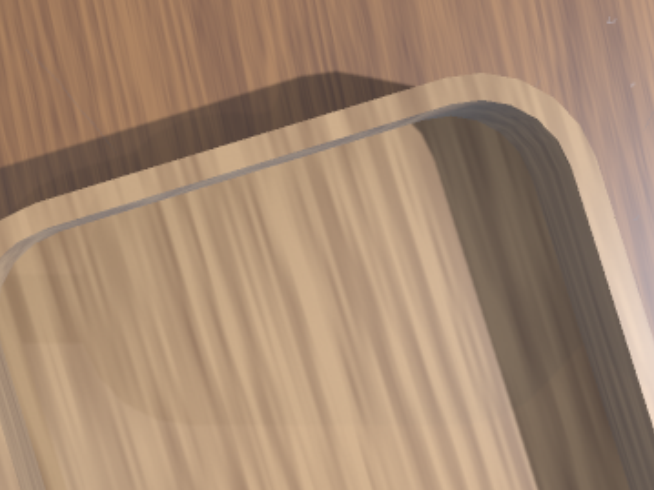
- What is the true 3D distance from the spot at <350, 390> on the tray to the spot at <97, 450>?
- 59mm
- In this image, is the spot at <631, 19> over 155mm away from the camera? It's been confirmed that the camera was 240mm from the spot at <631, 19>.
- yes
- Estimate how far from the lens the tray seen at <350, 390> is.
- 226mm
